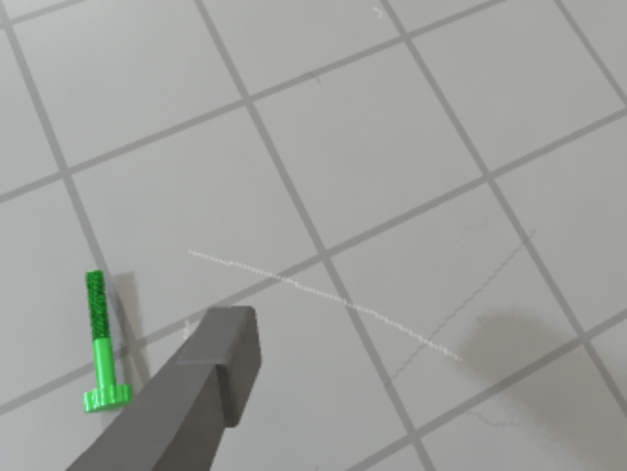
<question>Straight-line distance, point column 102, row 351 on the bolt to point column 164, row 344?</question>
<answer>Around 1.3 centimetres</answer>
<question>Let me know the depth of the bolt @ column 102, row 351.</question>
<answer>Around 17.5 centimetres</answer>
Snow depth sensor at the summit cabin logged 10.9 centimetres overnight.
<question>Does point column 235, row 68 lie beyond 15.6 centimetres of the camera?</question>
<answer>Yes</answer>
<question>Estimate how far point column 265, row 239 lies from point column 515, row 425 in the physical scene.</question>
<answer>Around 7.4 centimetres</answer>
